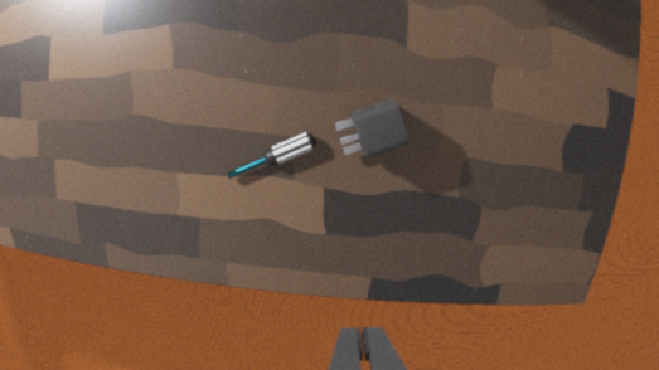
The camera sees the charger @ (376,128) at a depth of 30 centimeters.
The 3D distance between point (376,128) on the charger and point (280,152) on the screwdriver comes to 9 centimeters.
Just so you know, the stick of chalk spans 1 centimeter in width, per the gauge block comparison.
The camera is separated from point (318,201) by 36 centimeters.
